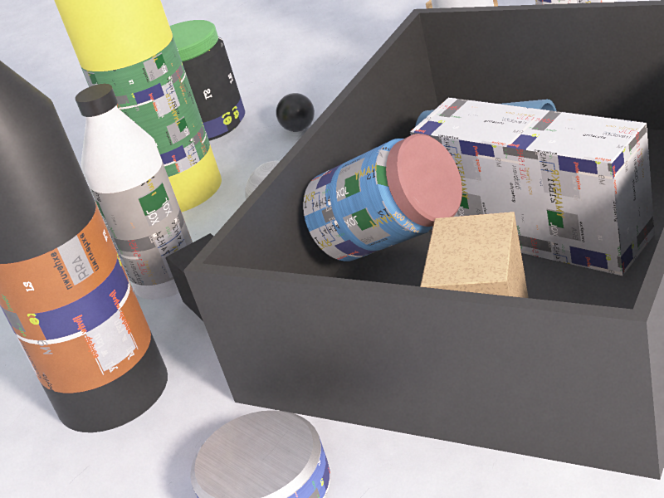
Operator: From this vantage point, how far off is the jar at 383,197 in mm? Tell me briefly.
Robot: 721 millimeters or so.
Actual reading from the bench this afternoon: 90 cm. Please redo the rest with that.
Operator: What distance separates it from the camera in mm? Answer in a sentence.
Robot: It's 900 millimeters.
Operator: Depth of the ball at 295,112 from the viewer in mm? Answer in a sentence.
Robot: It's 1314 millimeters away.
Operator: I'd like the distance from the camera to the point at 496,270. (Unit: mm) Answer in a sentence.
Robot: The camera is 820 millimeters from the point at 496,270.
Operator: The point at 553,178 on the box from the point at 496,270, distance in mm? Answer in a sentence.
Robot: It comes to 155 millimeters.
